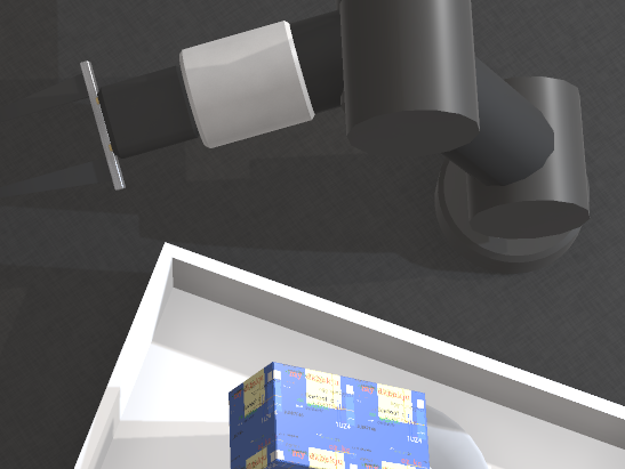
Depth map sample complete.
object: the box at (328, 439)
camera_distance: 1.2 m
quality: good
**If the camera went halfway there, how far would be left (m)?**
0.6 m

